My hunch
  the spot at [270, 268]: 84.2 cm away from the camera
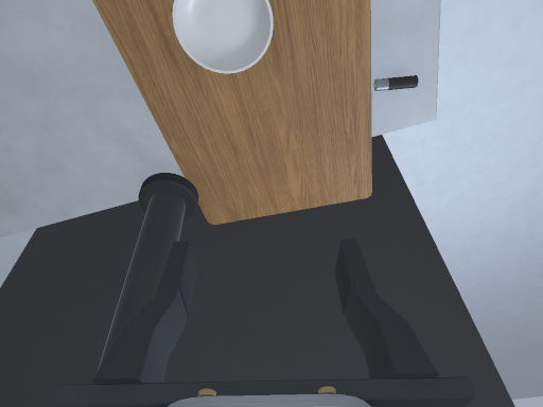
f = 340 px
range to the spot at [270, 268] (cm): 75.3
